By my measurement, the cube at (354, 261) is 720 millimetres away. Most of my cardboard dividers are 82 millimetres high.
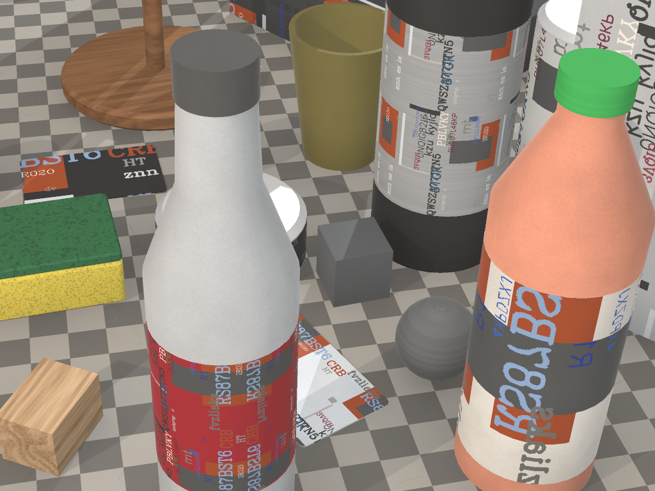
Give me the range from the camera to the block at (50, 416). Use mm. In camera coordinates, the block at (50, 416) has a depth of 611 millimetres.
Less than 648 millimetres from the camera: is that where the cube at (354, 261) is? No
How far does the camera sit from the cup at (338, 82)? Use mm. The range from the camera to the cup at (338, 82) is 805 millimetres.
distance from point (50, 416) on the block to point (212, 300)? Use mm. Going straight from point (50, 416) on the block to point (212, 300) covers 174 millimetres.
